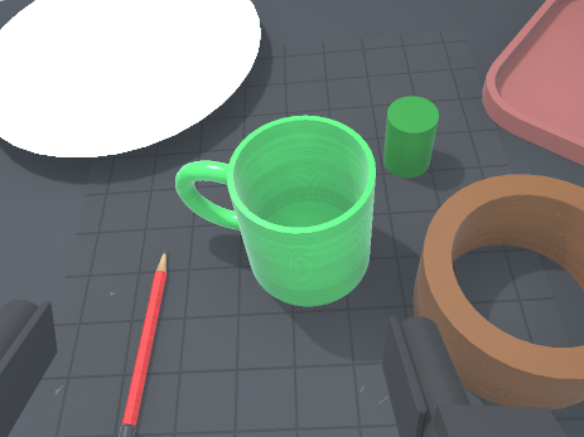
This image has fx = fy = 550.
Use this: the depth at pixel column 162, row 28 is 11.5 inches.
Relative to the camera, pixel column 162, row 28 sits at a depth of 11.5 inches.
